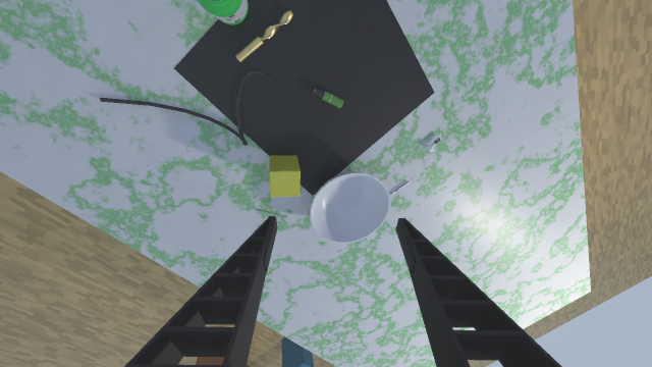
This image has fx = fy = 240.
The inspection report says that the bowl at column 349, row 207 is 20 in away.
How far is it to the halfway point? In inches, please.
10

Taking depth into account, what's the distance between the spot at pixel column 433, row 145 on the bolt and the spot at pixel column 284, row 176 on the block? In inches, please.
11.8

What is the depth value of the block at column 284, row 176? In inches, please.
14.7

